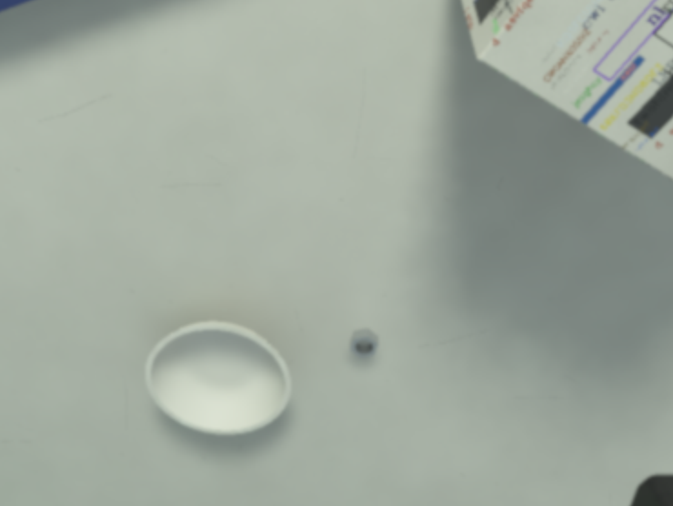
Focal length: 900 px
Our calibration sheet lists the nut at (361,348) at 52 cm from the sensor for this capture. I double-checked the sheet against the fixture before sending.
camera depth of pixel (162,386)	52 cm.
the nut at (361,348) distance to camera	52 cm.
